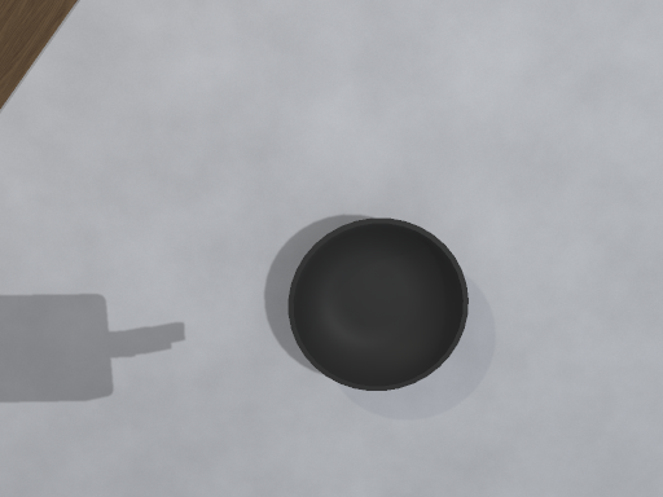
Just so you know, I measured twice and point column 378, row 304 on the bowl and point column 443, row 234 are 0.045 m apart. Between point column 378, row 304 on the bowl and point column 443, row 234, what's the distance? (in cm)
It's 4.5 centimetres, as stated.
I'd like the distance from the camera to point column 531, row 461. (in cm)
32 centimetres.
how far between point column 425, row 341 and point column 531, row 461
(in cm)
I get 9 centimetres.
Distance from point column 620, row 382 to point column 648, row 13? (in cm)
17.4 centimetres
